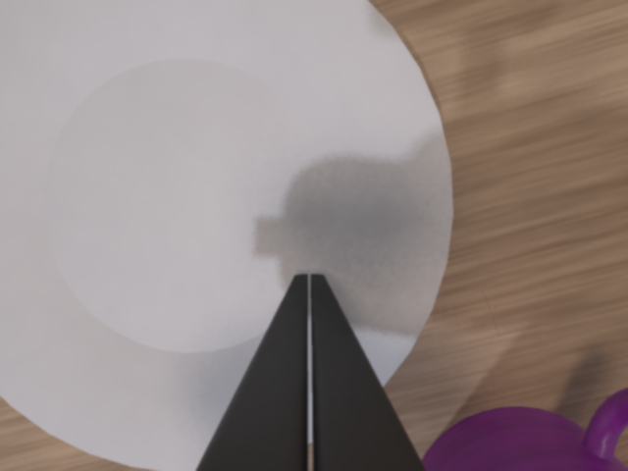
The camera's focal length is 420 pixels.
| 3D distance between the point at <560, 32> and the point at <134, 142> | 18.1 cm |
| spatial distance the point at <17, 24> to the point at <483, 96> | 19 cm |
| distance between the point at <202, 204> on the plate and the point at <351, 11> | 9.7 cm |
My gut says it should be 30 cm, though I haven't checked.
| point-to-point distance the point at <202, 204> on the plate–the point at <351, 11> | 9.7 cm |
